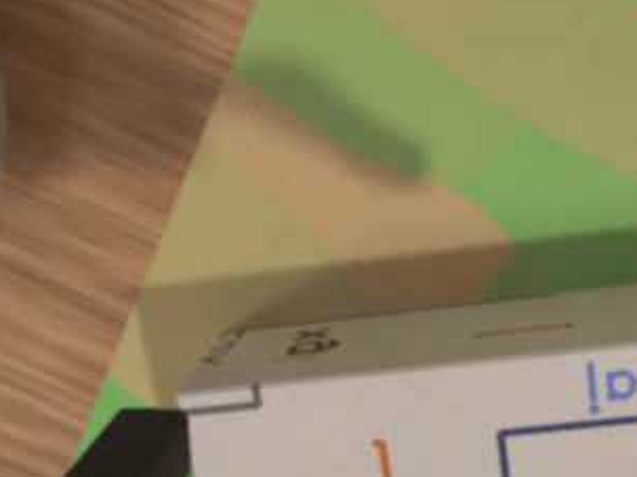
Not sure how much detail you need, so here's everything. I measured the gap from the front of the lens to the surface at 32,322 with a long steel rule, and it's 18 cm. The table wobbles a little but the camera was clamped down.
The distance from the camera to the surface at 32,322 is 18 cm.
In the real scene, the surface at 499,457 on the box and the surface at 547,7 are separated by 7.9 cm, point to point.
